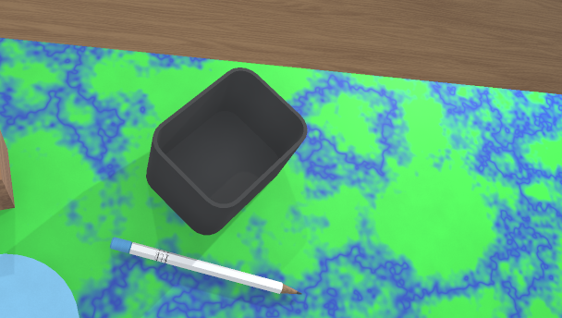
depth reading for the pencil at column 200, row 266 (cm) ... 38
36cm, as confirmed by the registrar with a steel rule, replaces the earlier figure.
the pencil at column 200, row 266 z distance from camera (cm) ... 36
